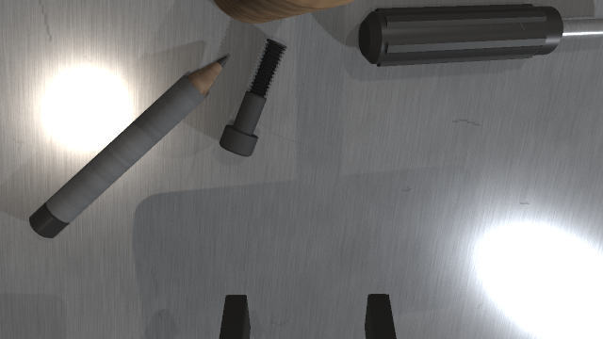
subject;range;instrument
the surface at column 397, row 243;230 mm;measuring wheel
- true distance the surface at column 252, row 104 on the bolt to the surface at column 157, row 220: 63 mm
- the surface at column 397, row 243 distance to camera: 230 mm
